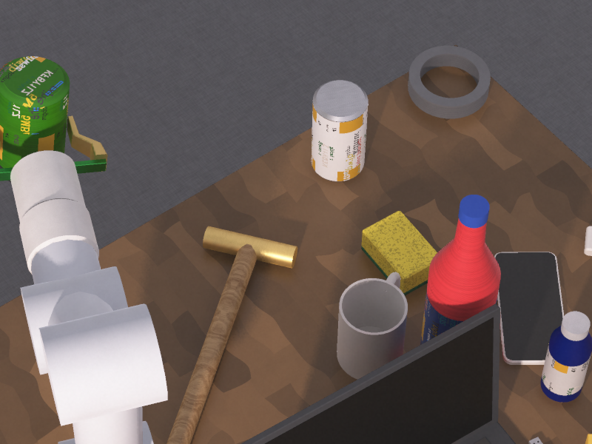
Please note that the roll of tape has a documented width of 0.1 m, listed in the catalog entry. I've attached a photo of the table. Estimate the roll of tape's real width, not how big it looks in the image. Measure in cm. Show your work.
Actual size ≈ 10.0 cm (given)
There's nothing to calculate: the width is 10.0 cm.
